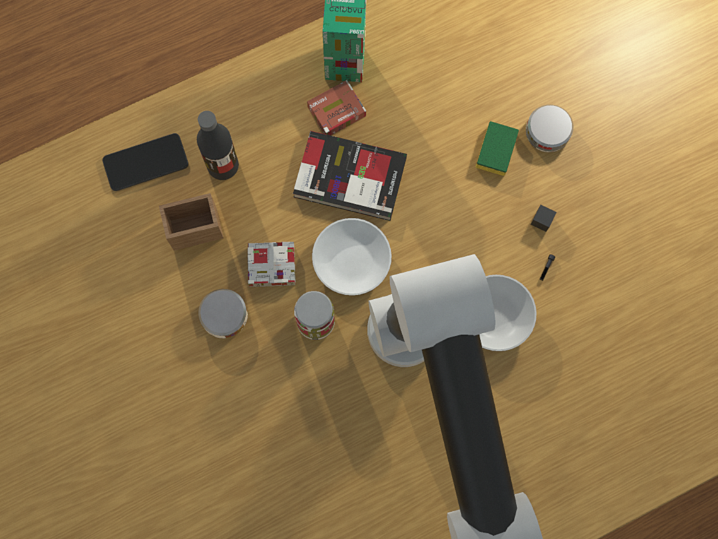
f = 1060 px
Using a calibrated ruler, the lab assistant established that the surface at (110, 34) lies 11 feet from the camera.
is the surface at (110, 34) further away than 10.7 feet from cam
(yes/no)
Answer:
yes
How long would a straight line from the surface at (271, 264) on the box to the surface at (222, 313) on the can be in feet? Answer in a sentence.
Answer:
The 3D distance between the surface at (271, 264) on the box and the surface at (222, 313) on the can comes to 0.5 feet.
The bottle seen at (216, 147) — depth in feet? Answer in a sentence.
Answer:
In camera coordinates, the bottle seen at (216, 147) has a depth of 6.6 feet.
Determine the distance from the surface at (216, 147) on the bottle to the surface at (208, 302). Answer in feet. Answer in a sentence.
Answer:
The surface at (216, 147) on the bottle and the surface at (208, 302) are 1 foot apart.
